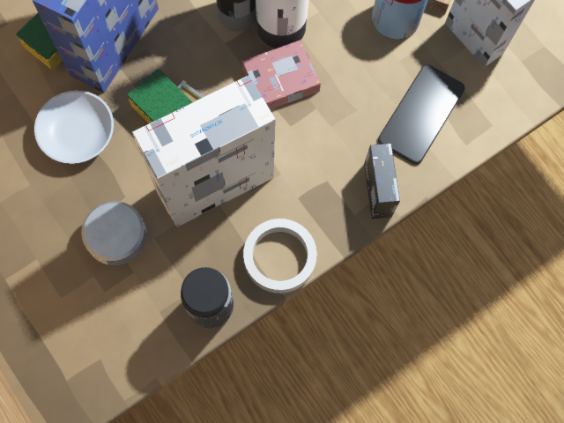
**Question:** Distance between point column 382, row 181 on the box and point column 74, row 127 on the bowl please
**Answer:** approx. 45.2 centimeters

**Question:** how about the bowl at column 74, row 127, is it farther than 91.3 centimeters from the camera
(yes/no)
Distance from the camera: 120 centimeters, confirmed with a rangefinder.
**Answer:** yes

